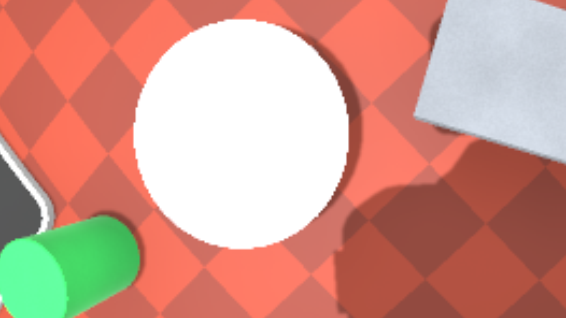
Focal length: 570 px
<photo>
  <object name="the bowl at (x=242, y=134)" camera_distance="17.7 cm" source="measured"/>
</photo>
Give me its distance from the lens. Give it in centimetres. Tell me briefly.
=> 17.7 cm from the camera.
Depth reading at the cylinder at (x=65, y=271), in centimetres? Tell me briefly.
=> 14.9 cm.
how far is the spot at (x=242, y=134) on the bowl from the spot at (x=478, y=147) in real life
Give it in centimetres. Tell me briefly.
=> It comes to 7.3 cm.
